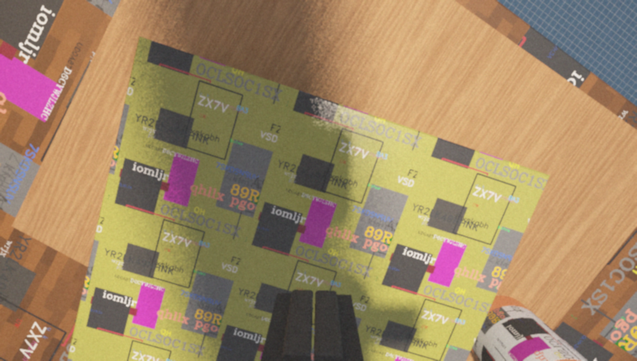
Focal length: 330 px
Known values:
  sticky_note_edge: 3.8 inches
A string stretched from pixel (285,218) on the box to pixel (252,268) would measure 1.4 inches.
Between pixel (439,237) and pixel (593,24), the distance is 54.1 inches.
